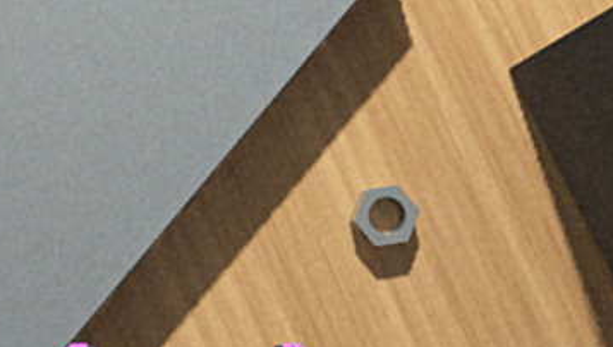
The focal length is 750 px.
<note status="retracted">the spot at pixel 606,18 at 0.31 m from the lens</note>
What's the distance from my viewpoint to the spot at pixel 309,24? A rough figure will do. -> 0.23 m
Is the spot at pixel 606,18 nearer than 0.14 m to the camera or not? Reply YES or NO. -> NO
